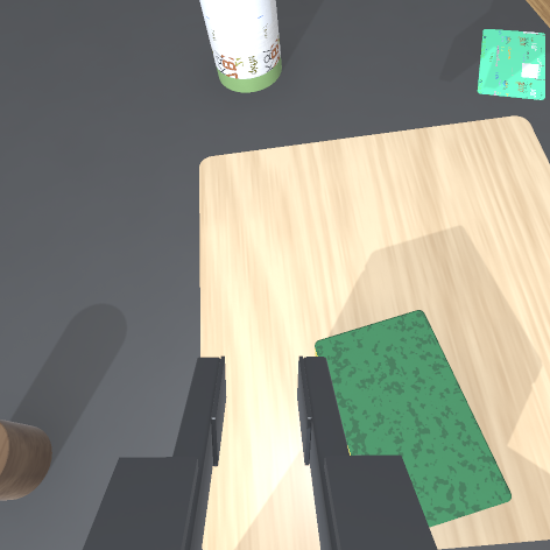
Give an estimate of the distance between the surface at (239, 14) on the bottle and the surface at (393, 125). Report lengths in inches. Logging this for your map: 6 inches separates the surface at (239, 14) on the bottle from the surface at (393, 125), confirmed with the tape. 6 inches
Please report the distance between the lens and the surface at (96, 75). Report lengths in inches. 17 inches
